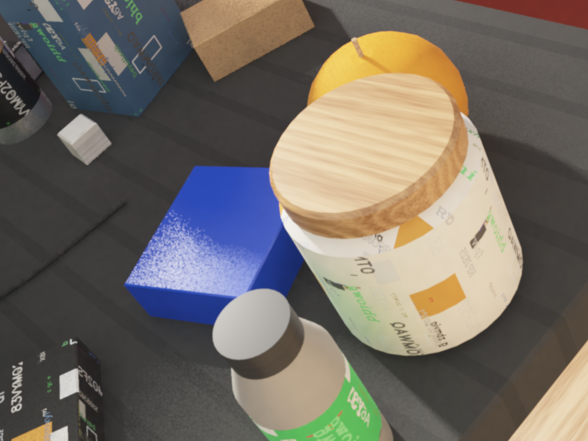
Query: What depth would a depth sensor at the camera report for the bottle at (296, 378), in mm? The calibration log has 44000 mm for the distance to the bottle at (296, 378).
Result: That 44000 mm doesn't fit this picture. I'd estimate 332 mm.
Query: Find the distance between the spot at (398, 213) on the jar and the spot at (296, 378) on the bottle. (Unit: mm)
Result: Approximately 71 mm.
